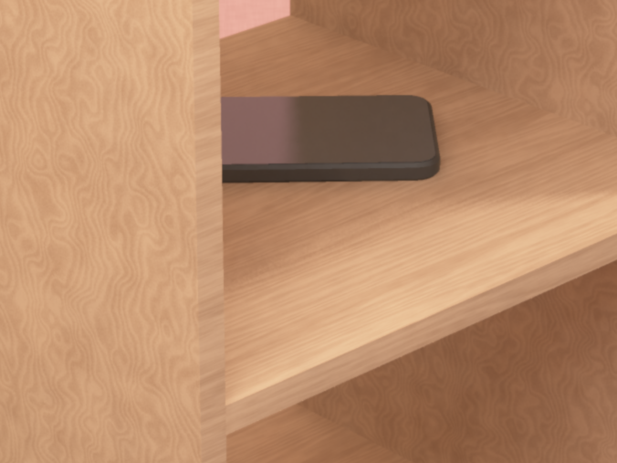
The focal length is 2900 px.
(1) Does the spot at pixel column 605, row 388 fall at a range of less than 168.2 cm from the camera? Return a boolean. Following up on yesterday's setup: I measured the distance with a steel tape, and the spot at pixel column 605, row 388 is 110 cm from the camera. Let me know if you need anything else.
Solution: true
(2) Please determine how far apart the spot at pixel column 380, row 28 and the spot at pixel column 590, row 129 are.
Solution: 11.2 cm
